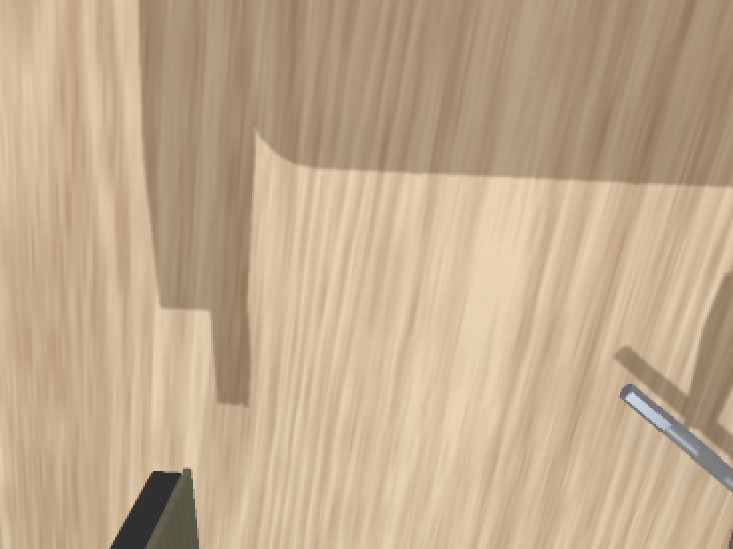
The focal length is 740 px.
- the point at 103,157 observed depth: 12.8 cm
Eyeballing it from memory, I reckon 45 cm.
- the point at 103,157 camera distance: 12.8 cm
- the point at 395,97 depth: 12 cm
